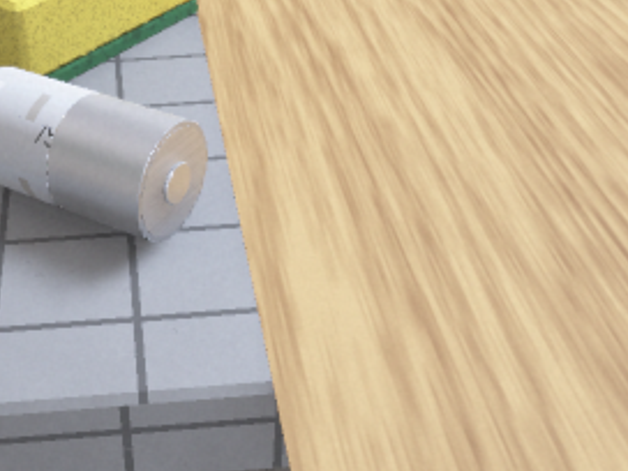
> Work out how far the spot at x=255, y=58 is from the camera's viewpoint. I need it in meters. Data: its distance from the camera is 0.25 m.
No need to estimate: it's 0.25 m.
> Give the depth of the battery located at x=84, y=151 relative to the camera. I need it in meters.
0.17 m from the camera.
